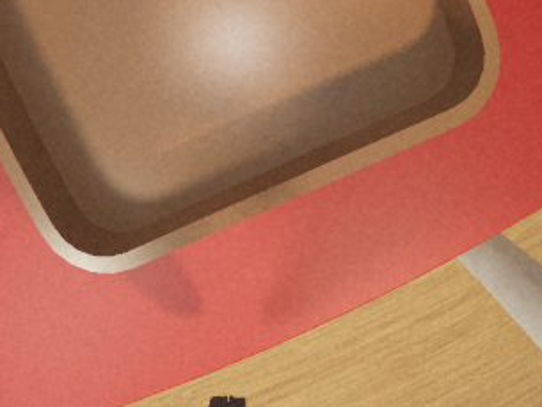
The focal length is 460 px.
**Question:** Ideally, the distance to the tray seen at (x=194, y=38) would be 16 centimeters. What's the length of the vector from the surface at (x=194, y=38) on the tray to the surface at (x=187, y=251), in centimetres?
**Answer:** 7

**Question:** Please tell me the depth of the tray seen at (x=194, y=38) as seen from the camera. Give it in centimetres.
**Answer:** 13

